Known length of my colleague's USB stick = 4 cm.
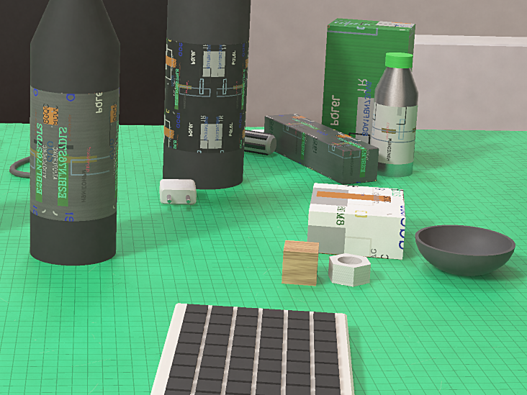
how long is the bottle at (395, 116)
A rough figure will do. Approx. 14 cm
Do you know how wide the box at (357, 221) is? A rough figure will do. Approx. 9 cm
